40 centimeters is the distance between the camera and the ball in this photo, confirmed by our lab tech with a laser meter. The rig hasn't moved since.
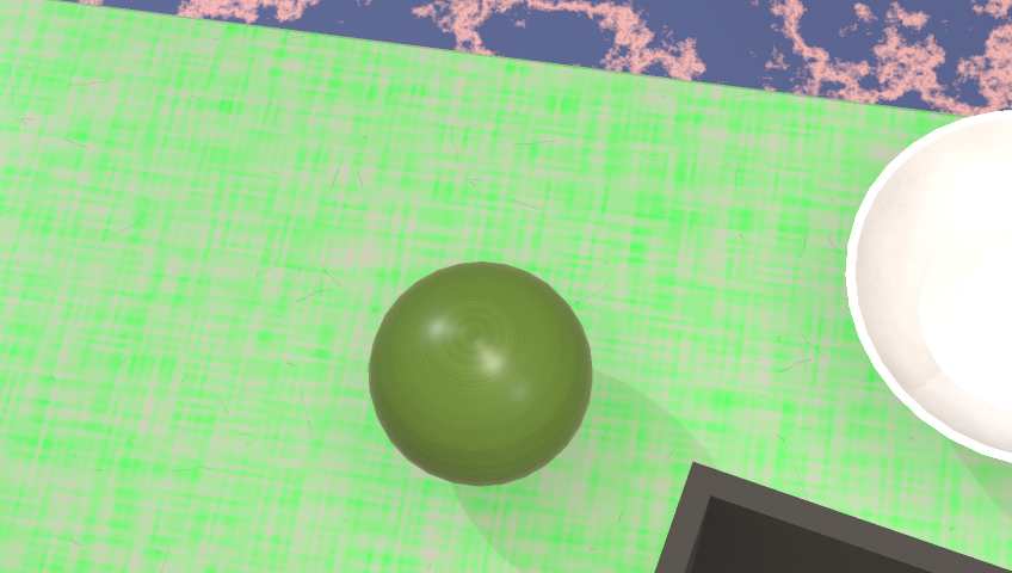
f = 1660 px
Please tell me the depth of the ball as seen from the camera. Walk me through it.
Distance from the camera = 40.0 cm (as stated)
Answer: 40.0 cm
